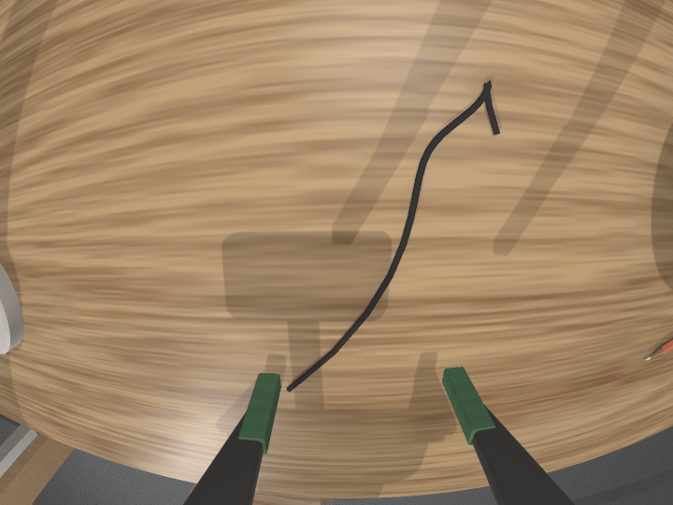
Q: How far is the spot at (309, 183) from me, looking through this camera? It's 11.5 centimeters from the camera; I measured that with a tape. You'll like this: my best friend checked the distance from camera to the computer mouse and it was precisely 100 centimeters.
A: From what you told me, 11.5 centimeters.
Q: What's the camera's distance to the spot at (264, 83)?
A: The depth is 10.5 centimeters.
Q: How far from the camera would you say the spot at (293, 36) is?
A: The depth is 10 centimeters.
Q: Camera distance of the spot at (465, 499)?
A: That's 111.7 centimeters.
